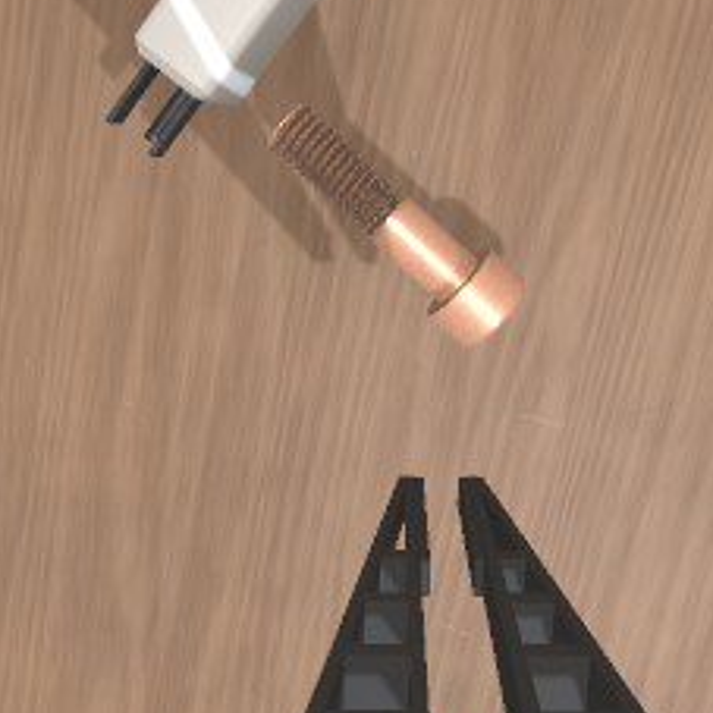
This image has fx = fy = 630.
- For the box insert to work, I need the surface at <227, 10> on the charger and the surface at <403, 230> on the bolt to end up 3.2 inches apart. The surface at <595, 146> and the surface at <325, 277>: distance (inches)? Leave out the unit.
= 3.3
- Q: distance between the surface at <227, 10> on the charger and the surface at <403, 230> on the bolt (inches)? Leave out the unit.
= 2.6
